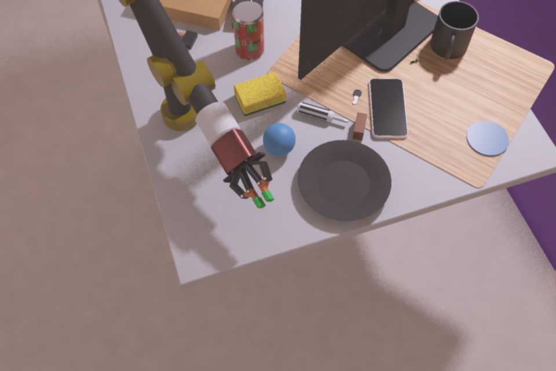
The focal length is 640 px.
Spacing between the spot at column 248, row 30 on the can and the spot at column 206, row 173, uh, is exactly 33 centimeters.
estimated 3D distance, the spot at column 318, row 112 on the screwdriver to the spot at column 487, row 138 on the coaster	37 centimeters.
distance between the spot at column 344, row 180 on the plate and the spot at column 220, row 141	28 centimeters.
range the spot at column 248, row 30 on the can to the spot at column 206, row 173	33 centimeters.
